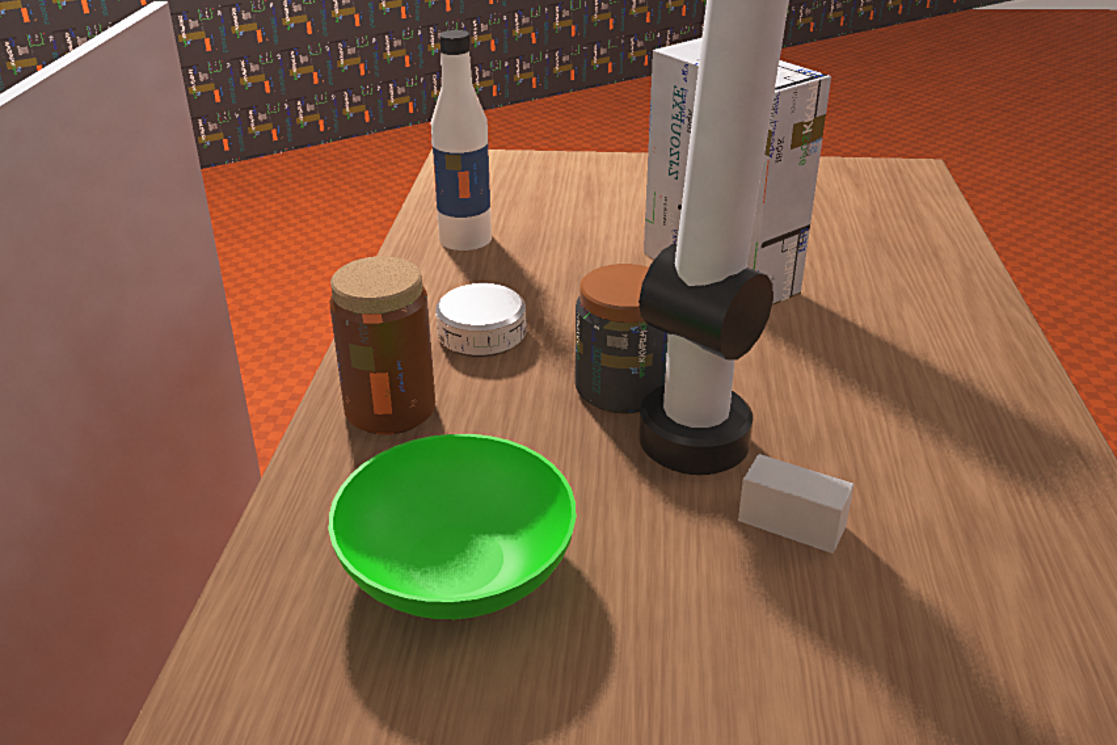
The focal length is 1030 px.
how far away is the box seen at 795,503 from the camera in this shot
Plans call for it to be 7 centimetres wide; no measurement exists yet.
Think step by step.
Physical span ≈ 4.9 cm
Edges: (784, 535), (805, 469)
Apparent span = √((805 − 784)² + (535 − 469)²) = 69 px
Depth = focal length × physical span ÷ apparent span = 1030 × 4.9 ÷ 69 = 73.1 cm
